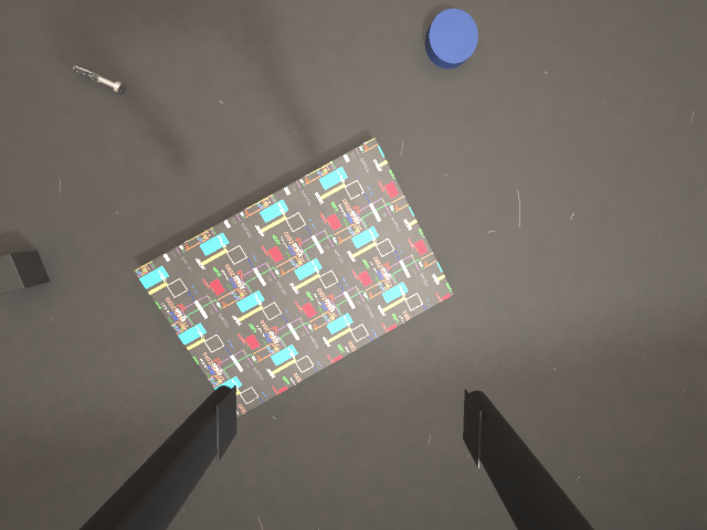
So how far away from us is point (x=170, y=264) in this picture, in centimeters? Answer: It's 30.2 cm away.
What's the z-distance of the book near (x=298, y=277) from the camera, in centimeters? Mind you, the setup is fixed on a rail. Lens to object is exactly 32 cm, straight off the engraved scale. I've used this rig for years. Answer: That's 32 cm.
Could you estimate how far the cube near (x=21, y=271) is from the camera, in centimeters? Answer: Depth: 28.6 cm.
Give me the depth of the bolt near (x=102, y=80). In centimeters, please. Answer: It's 28.8 cm away.
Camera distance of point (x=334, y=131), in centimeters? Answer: The camera is 32.1 cm from point (x=334, y=131).
